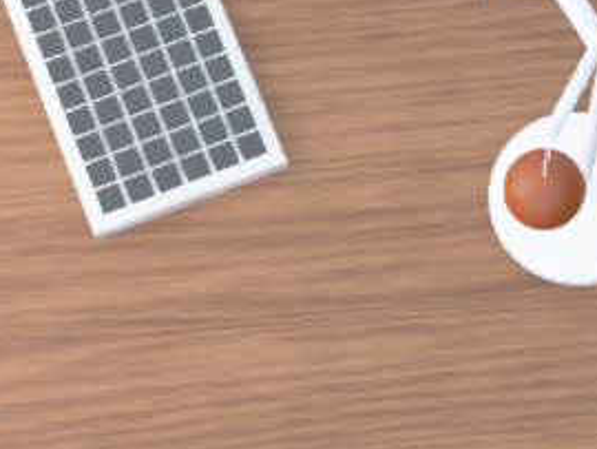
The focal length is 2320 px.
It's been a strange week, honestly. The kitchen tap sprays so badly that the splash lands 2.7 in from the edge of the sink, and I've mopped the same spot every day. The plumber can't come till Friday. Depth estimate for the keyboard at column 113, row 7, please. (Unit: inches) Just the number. 59.6
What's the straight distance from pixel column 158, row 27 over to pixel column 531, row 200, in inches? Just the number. 16.3
